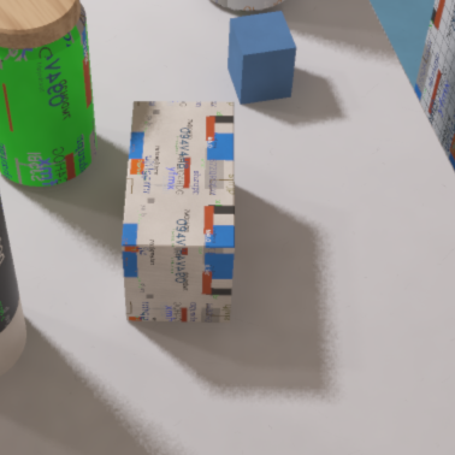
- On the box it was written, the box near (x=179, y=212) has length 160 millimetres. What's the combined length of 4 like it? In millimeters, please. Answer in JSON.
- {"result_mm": 640}
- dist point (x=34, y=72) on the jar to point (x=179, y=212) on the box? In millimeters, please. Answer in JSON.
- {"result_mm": 147}
